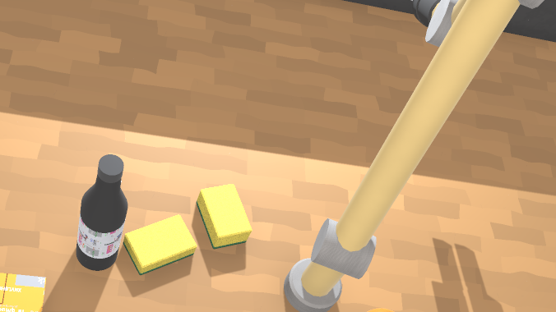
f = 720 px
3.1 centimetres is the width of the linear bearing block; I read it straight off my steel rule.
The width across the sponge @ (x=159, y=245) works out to 6.4 centimetres.
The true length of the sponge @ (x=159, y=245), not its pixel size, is 9.5 centimetres.
